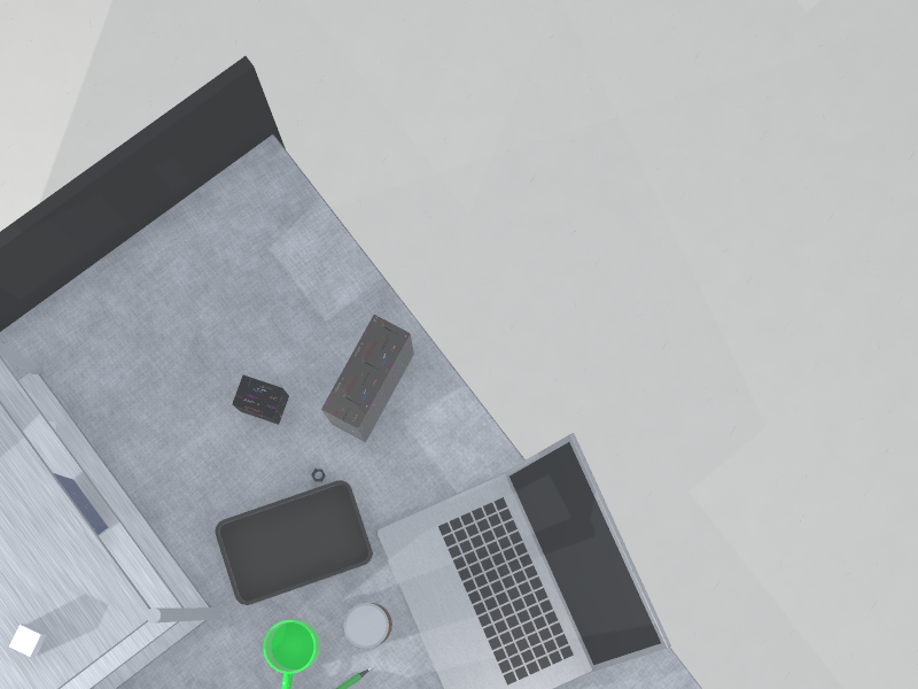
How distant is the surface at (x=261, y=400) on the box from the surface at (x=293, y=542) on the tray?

approximately 0.23 meters

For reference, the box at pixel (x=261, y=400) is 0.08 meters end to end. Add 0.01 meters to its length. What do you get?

0.09 meters

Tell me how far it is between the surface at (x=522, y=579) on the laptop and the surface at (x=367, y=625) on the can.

approximately 0.27 meters

